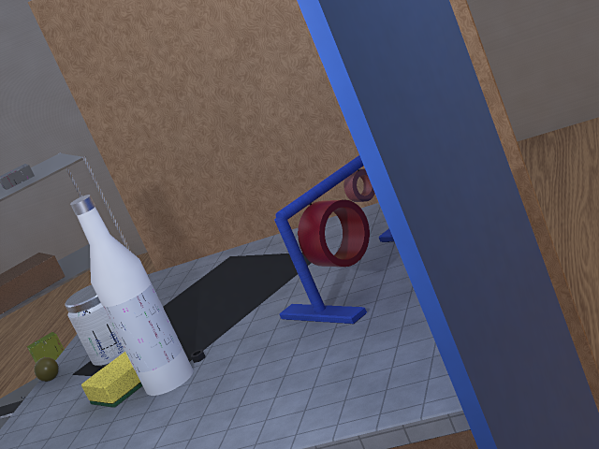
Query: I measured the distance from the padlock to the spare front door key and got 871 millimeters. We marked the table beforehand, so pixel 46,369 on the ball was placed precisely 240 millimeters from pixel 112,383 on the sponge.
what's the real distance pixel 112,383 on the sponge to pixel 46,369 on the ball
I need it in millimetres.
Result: 240 millimeters
